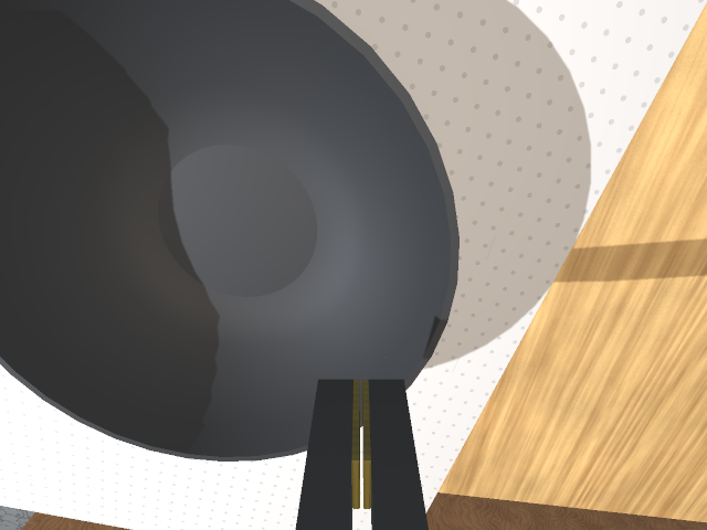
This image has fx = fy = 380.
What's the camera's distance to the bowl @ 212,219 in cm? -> 18.8
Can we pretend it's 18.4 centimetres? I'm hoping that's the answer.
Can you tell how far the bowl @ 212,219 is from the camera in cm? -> 18.8
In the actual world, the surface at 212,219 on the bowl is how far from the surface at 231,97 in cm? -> 5.9
